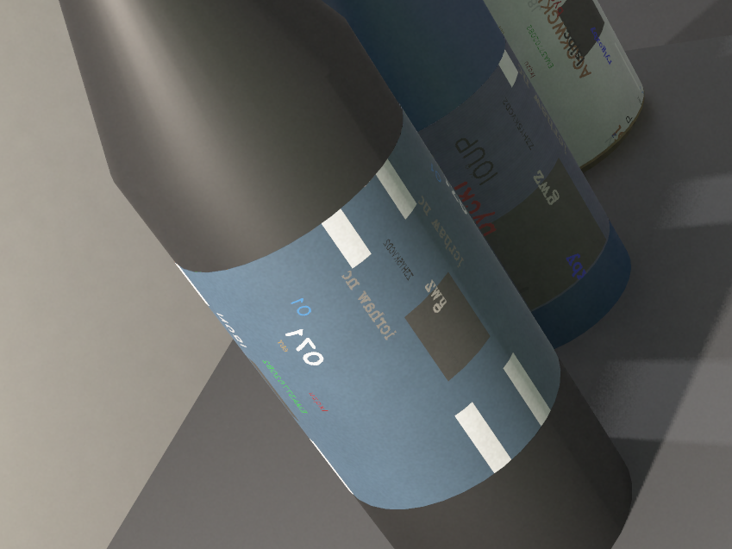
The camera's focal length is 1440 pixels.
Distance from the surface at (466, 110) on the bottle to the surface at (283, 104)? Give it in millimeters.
110
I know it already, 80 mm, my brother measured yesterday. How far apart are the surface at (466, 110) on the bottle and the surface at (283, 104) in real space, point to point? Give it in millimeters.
80
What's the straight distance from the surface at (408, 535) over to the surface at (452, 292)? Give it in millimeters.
47
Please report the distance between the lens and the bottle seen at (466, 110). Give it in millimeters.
276
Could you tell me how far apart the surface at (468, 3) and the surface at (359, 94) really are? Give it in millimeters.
74
